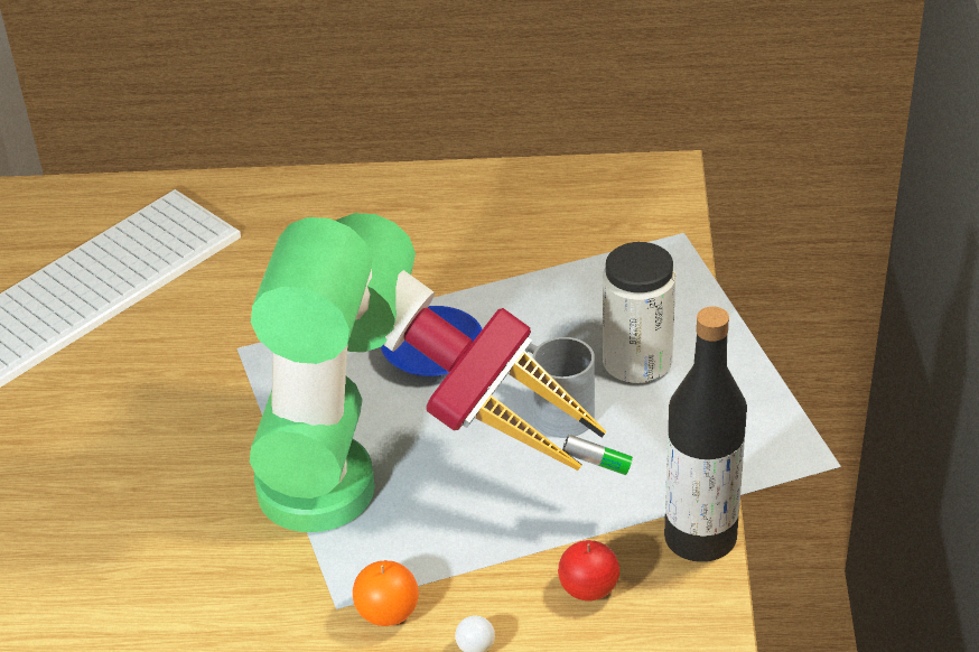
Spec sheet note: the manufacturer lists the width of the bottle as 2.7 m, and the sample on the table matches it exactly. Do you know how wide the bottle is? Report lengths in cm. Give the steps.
2.7 m can't be right, so I'll go by the picture.
Depth ≈ 188.7 cm
Edges: (667, 432), (744, 436)
Size in the image = √((744 − 667)² + (436 − 432)²) = 77 px
Focal length ≈ 1920 px
Physical size = depth × size in the image / focal length = 188.7 × 77 / 1920 = 7.6 cm
